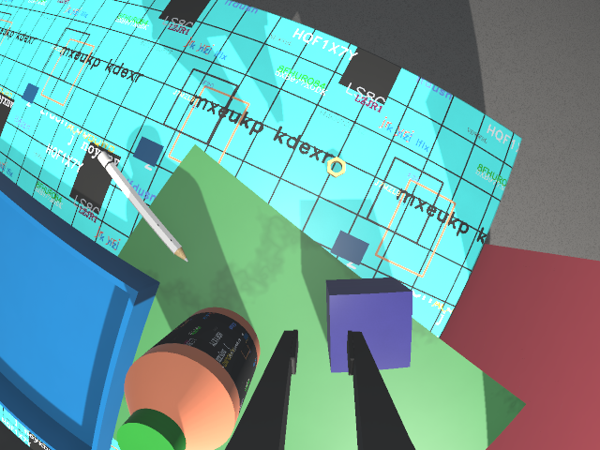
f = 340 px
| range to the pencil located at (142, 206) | 9.5 inches |
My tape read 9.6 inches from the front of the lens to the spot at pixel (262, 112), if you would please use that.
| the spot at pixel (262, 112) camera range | 9.6 inches |
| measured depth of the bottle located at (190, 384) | 5.7 inches |
